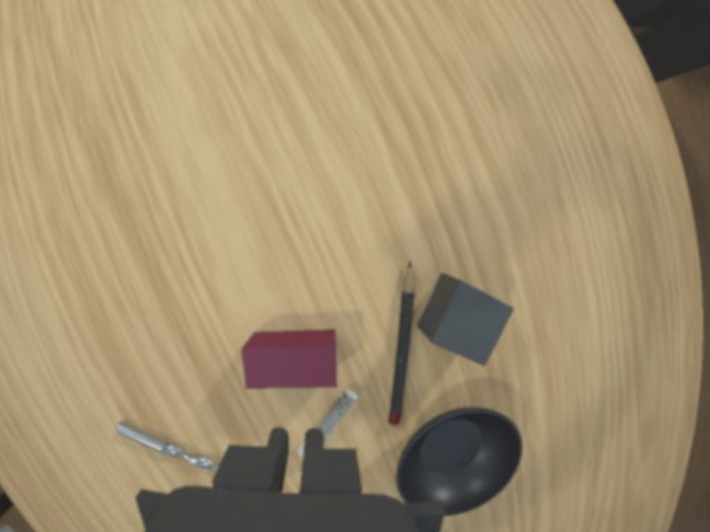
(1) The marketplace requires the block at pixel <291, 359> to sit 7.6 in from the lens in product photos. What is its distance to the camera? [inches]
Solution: It's about 9 in away.
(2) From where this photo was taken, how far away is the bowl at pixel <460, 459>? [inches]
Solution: Approximately 11.3 in.
